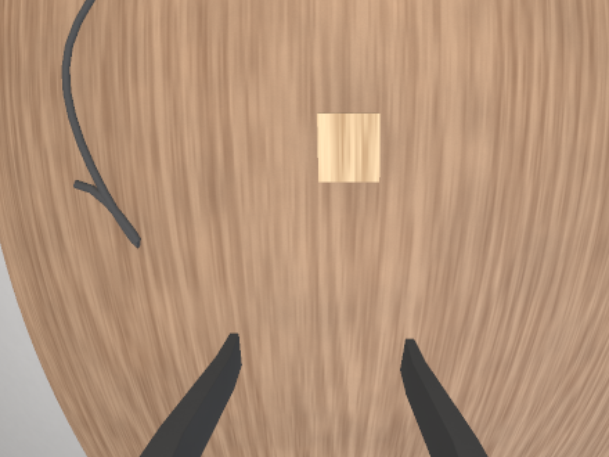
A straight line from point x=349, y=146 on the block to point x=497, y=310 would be 0.144 m long.
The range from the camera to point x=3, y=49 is 0.184 m.
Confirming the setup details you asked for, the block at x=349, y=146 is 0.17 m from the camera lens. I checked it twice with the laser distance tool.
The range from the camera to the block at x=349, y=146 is 0.17 m.
